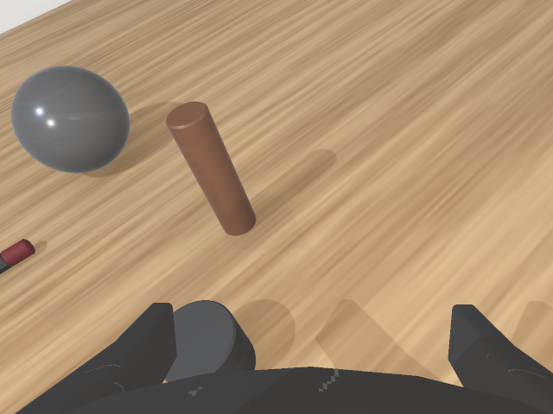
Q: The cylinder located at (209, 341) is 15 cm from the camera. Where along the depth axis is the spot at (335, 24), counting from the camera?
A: 35.3 cm.
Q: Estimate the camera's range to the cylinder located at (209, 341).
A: 15 cm.
